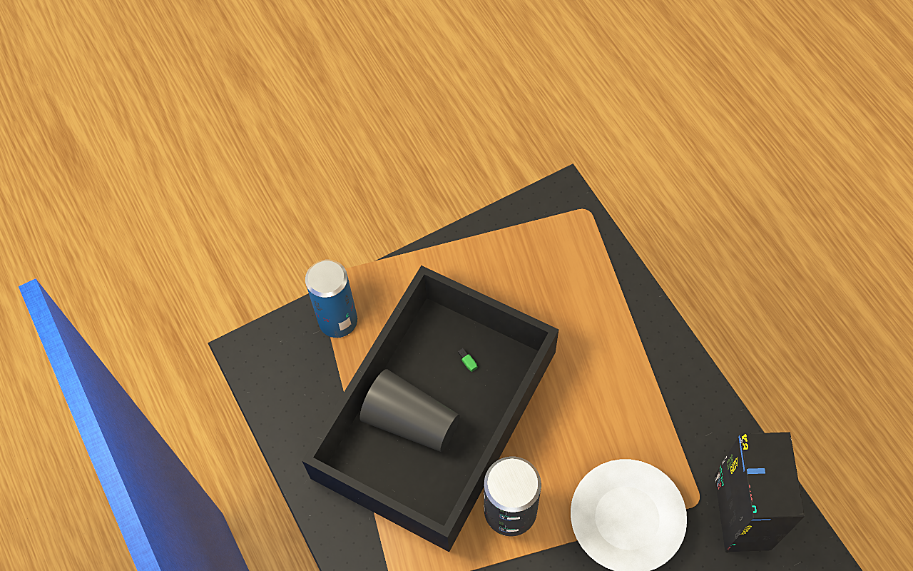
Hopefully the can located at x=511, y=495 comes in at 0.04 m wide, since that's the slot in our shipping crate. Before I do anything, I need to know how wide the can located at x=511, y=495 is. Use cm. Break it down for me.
Depth ≈ 128.5 cm
Opposite edges: (484, 496), (539, 496)
Size in the image = 539 - 484 = 55 px
Focal length ≈ 1120 px
Physical size = depth × size in the image / focal length = 128.5 × 55 / 1120 = 6.3 cm
